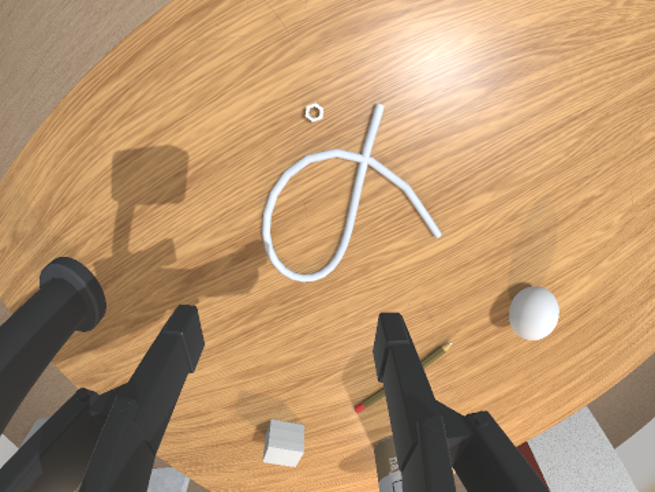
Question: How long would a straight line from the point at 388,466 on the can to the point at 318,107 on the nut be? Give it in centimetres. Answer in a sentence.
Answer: As the crow flies, the point at 388,466 on the can to the point at 318,107 on the nut is 42.9 cm.

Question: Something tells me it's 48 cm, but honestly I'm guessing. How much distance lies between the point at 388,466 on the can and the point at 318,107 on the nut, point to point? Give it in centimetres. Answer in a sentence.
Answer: The Euclidean distance from the point at 388,466 on the can to the point at 318,107 on the nut measures 42.9 cm.

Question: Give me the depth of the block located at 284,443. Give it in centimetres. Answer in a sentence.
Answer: Measured from the camera, the block located at 284,443 is 34.9 cm away.

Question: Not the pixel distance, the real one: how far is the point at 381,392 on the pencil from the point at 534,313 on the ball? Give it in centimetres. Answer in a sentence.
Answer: The segment joining the point at 381,392 on the pencil and the point at 534,313 on the ball has a length of 19.3 cm.

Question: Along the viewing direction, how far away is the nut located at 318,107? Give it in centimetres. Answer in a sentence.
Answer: The range from the camera to the nut located at 318,107 is 22.6 cm.

